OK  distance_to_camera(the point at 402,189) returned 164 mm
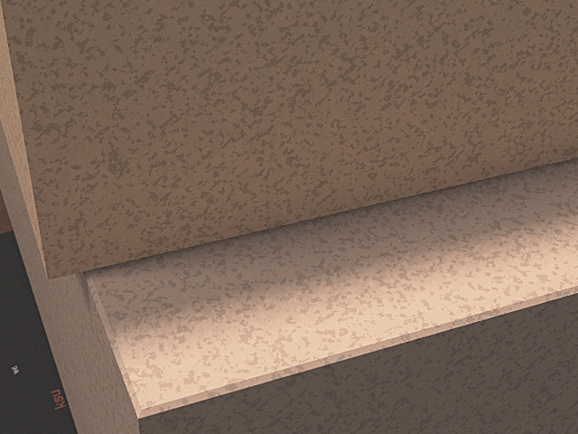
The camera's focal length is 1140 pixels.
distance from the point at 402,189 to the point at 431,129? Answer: 10 mm
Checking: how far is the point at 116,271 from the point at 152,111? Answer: 25 mm
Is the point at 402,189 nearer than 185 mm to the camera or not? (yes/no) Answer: yes
